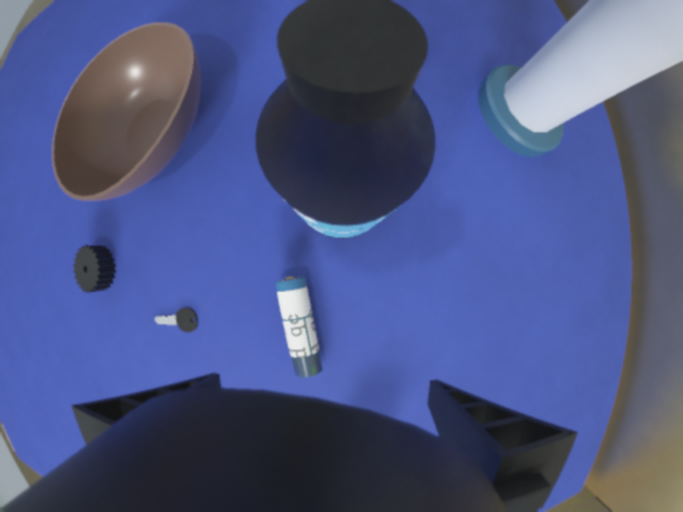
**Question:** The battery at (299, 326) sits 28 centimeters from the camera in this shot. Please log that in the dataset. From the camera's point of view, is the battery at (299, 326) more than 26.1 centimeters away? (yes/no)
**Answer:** yes

